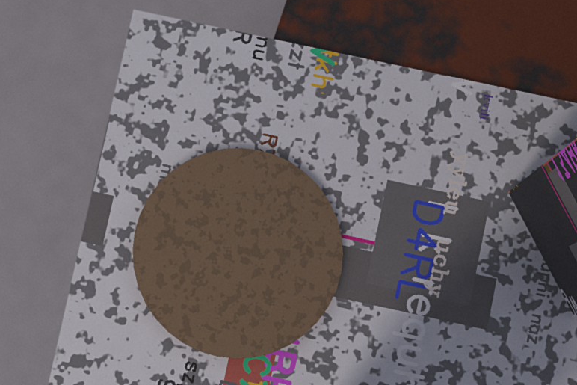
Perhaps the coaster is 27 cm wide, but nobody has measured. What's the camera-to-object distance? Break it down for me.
Actual span ≈ 8.6 cm
Opposite edges: (163, 179), (311, 327)
Span in pixels = √((311 − 163)² + (327 − 179)²) = 209 px
Focal length ≈ 1980 px
Depth = focal length × actual span / span in pixels = 1980 × 8.6 / 209 = 81.5 cm
